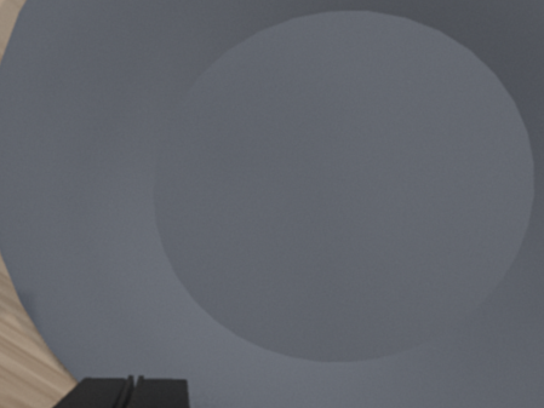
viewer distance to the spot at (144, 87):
5.4 inches.
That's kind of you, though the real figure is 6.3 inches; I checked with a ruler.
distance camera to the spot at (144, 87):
6.3 inches.
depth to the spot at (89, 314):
7.2 inches.
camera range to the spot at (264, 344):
7.8 inches.
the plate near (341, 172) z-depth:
6.8 inches.
